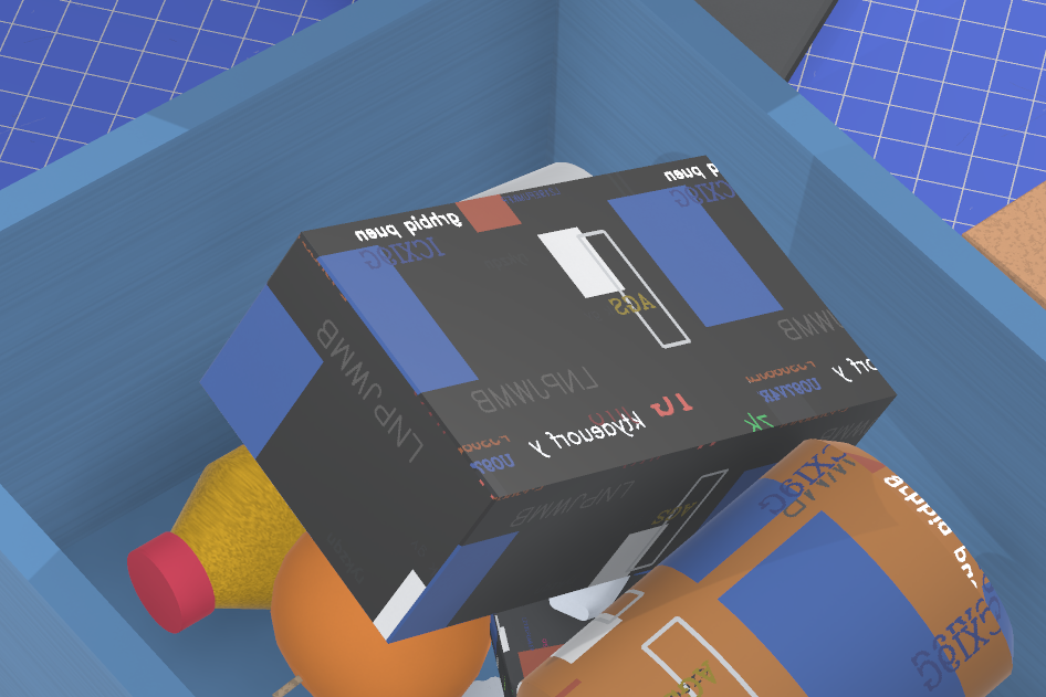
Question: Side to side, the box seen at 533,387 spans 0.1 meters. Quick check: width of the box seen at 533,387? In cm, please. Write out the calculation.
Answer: Physical size: about 10.0 cm, as given
So the width is 10.0 cm.
